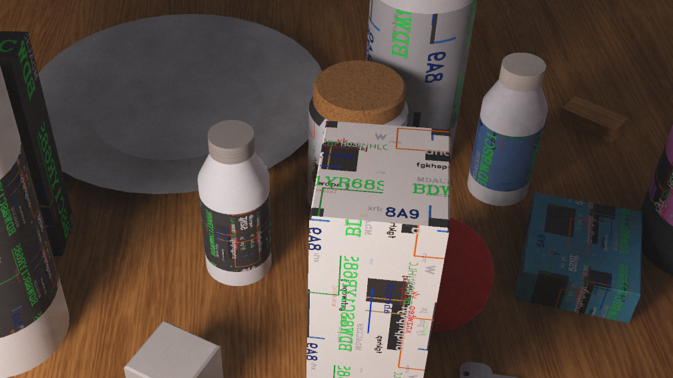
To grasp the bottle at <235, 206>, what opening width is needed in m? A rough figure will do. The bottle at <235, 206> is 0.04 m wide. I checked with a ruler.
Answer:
0.04 m.
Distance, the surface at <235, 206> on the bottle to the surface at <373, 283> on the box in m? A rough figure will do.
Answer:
About 0.15 m.
